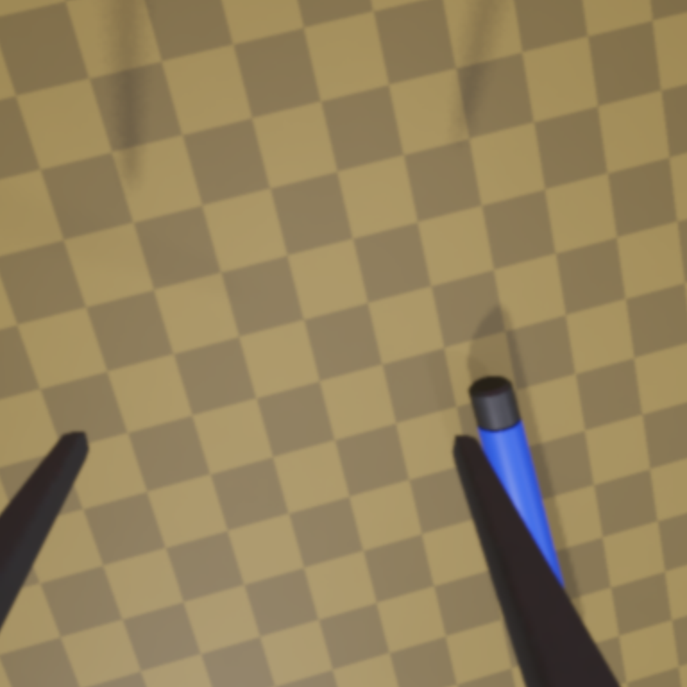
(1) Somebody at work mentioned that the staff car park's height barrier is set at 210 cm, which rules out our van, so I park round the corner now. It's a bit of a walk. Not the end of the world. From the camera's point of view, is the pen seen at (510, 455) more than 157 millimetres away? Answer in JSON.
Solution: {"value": false}
